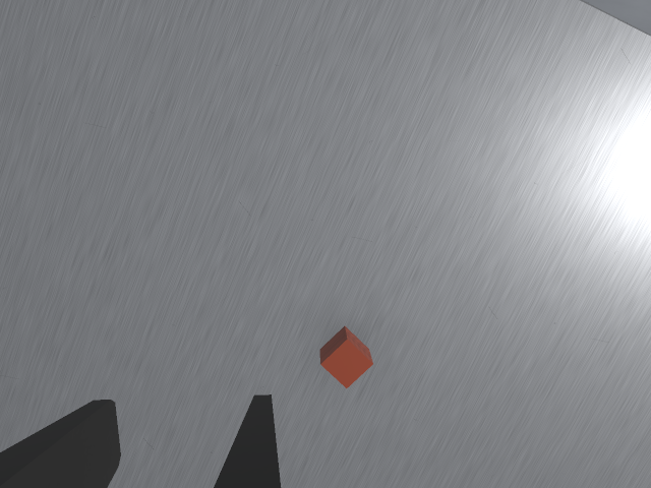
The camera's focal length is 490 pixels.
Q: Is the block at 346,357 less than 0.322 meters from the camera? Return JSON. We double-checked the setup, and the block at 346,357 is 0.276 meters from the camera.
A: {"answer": true}
